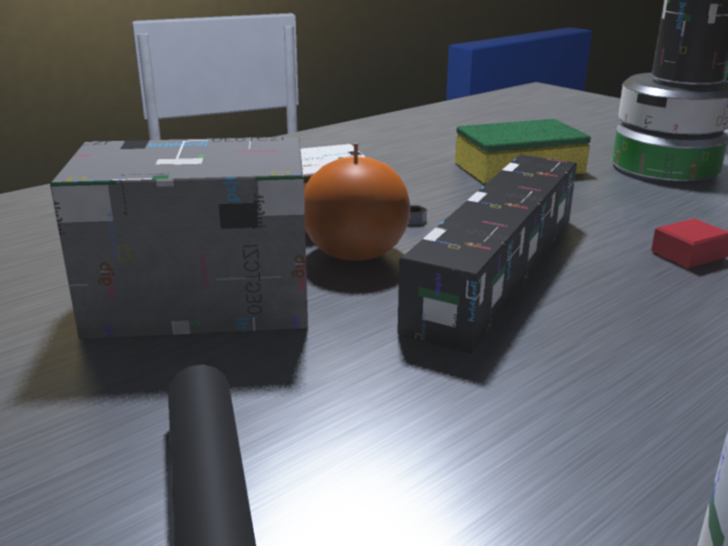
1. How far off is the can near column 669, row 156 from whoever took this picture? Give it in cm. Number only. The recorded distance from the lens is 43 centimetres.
43
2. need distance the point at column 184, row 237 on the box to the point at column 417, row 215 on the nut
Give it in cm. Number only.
14.5
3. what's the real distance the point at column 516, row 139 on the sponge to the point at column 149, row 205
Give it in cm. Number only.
24.6
